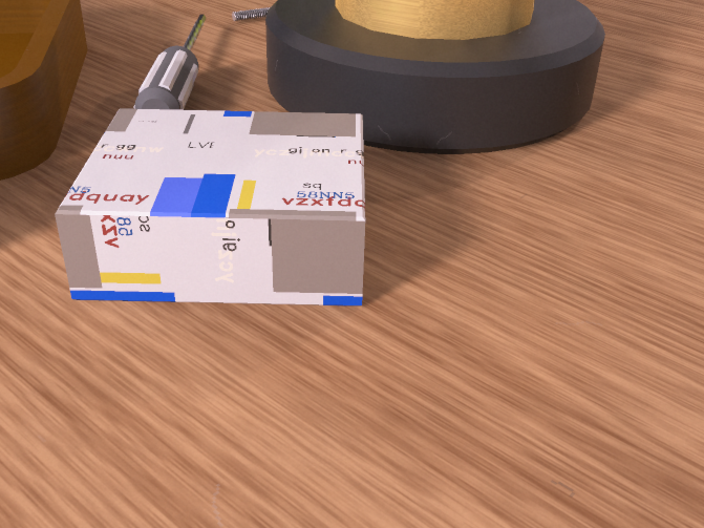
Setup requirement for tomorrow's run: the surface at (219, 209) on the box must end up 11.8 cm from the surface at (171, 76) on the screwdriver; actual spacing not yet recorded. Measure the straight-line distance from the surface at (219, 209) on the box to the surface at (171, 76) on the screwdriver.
12.8 cm
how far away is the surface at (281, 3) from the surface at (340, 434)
21.8 cm
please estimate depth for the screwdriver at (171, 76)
31.5 cm
